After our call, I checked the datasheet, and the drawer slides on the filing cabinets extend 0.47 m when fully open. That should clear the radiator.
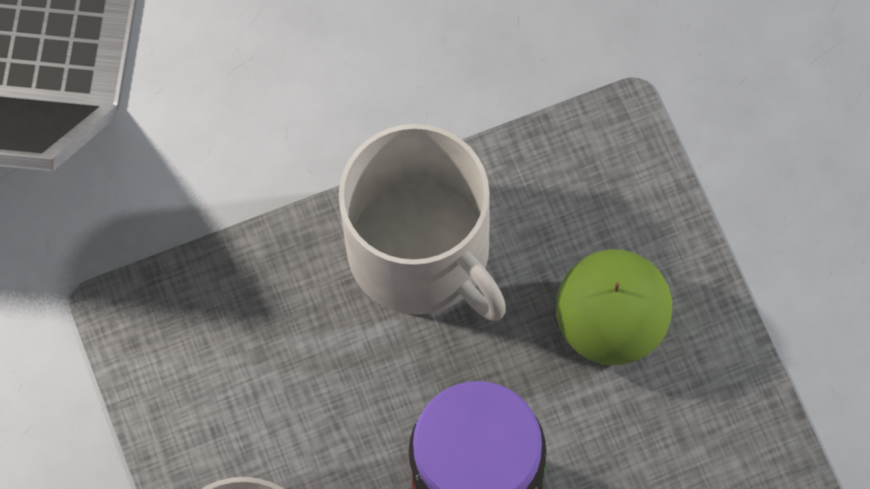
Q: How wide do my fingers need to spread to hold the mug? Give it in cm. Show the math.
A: Distance from the camera ≈ 154.0 cm
Opposite edges: (344, 237), (489, 217)
Apparent span = √((489 - 344)² + (237 - 217)²) = 146 px
Focal length ≈ 2580 px
Physical span = distance from the camera · apparent span / focal length = 154.0 · 146 / 2580 = 8.7 cm
